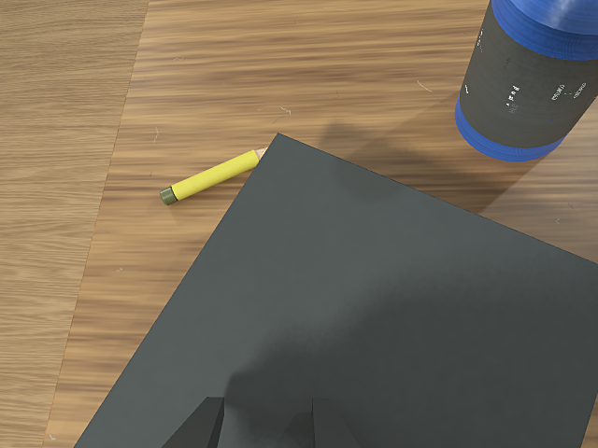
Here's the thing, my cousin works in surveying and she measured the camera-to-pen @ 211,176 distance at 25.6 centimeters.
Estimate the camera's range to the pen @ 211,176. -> 25.6 centimeters.
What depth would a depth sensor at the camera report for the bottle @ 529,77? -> 19 centimeters.
